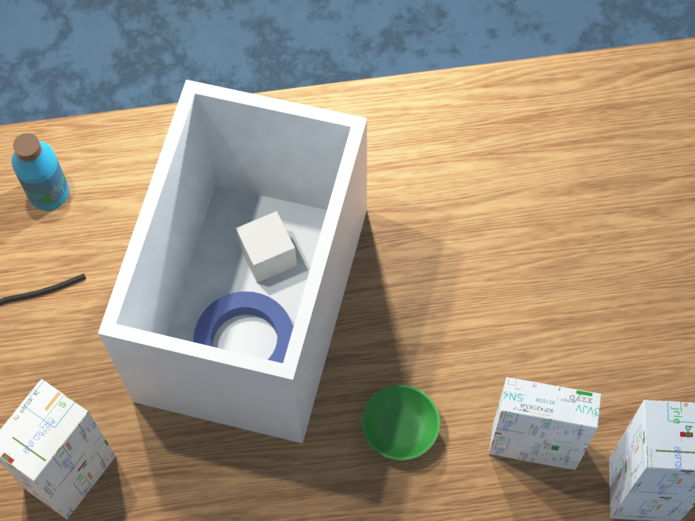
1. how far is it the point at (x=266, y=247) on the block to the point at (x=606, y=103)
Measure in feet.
1.5 feet.
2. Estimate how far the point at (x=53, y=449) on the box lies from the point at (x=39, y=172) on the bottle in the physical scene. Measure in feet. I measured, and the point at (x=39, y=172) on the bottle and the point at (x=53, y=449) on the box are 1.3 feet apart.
1.3 feet.
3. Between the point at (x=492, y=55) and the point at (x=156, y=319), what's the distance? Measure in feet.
4.7 feet.
